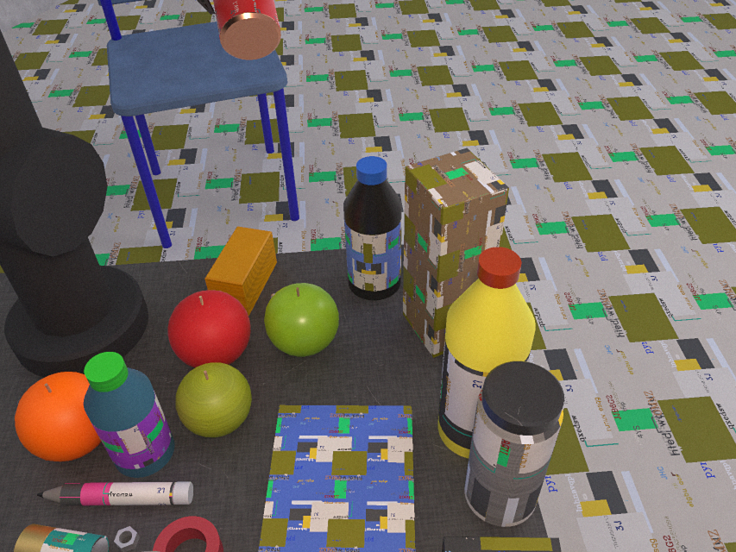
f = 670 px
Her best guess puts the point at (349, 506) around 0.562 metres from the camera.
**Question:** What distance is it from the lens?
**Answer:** The distance from the camera to the point at (349, 506) is 0.55 metres.

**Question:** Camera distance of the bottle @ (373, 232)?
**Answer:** The camera is separated from the bottle @ (373, 232) by 0.672 metres.

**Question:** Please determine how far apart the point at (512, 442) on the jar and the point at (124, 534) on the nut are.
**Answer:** The vector from the point at (512, 442) on the jar to the point at (124, 534) on the nut has a length of 0.328 metres.

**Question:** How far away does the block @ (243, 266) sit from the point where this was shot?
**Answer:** Measured from the camera, the block @ (243, 266) is 0.712 metres away.

